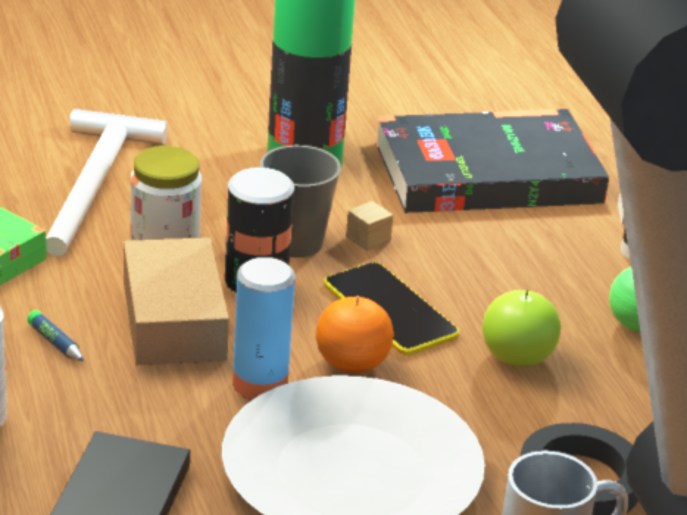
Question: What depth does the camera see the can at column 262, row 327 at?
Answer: 1724 mm

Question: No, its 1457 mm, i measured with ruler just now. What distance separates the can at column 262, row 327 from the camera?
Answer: 1457 mm

